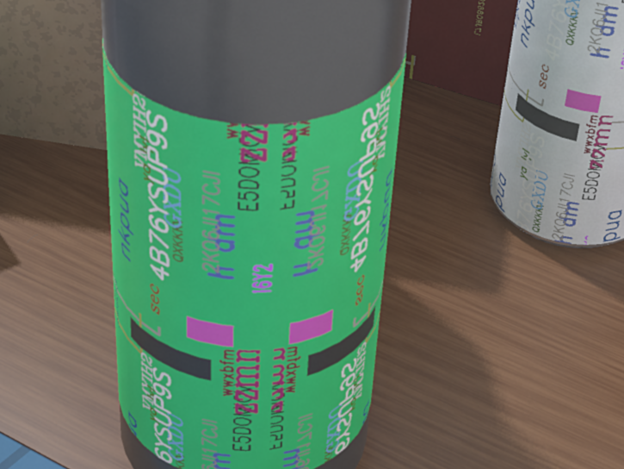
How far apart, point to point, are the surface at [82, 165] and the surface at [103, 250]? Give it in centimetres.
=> Approx. 4.5 centimeters.
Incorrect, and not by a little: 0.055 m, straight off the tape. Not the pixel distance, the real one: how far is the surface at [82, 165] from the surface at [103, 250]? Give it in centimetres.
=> 5.5 centimeters.
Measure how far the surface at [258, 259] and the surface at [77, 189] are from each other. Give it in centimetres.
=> Approx. 21.4 centimeters.
